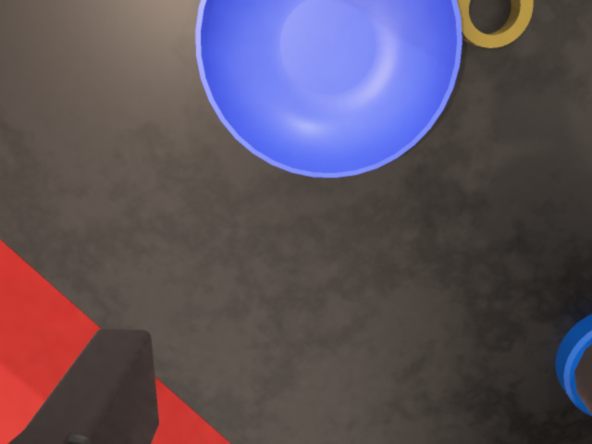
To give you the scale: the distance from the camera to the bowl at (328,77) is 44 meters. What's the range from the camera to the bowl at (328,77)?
I think there's been a mix-up: it looks like 0.395 meters, not 44 meters.
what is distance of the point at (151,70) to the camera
It's about 0.403 meters away.
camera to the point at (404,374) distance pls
That's 0.47 meters.
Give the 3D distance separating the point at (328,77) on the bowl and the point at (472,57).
That's roughly 0.096 meters.
